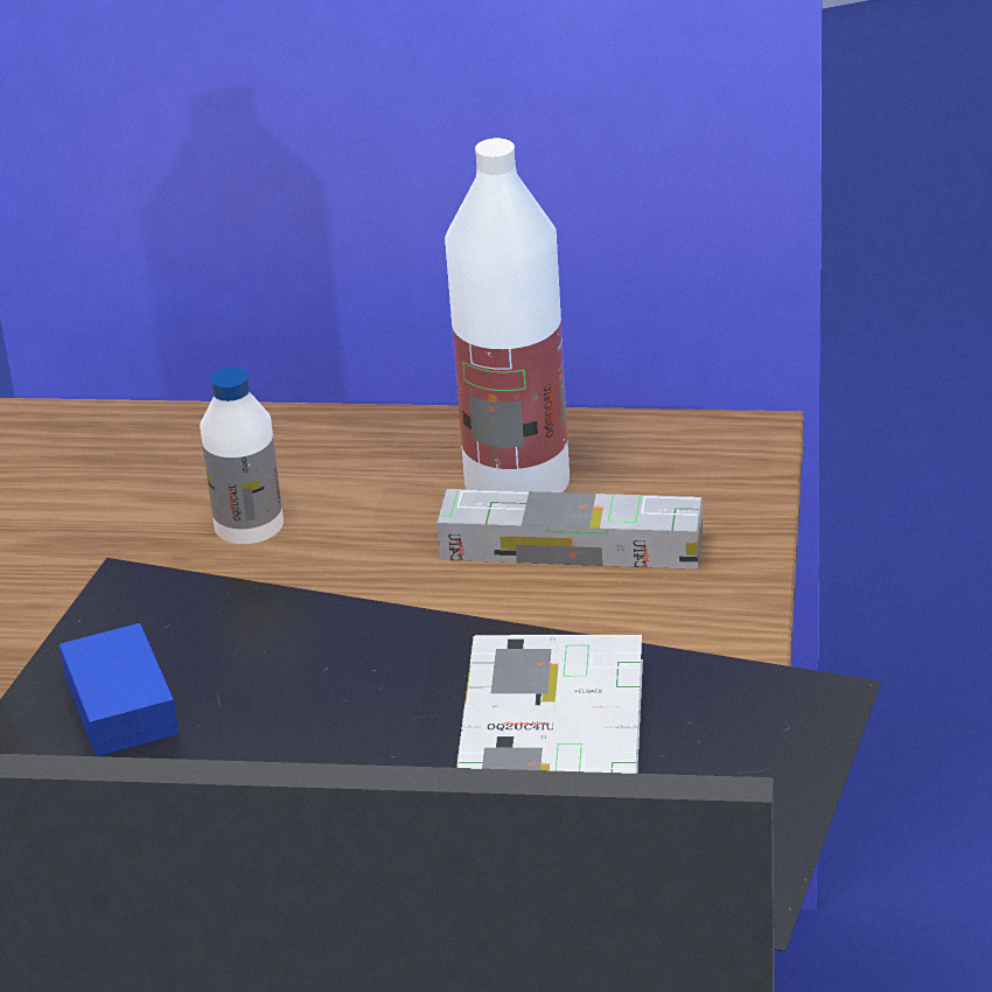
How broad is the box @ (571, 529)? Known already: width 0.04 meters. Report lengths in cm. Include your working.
Actual size ≈ 4.0 cm (as stated)
Answer: 4.0 cm
